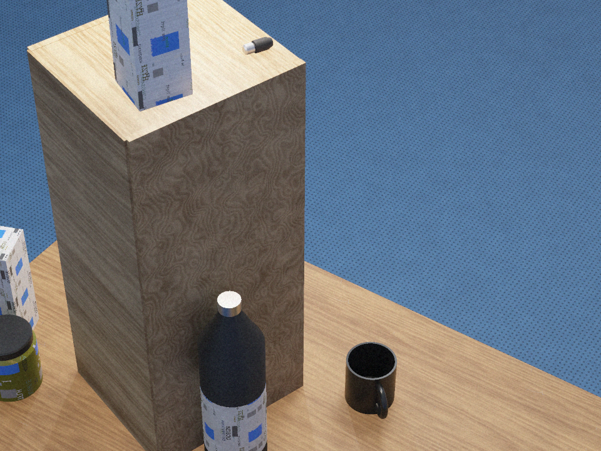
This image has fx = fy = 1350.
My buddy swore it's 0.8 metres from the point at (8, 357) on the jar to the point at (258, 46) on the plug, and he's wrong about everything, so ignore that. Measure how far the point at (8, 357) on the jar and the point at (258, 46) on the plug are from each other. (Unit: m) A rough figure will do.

~0.6 metres

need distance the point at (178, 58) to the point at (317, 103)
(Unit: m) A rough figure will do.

That's roughly 2 metres.

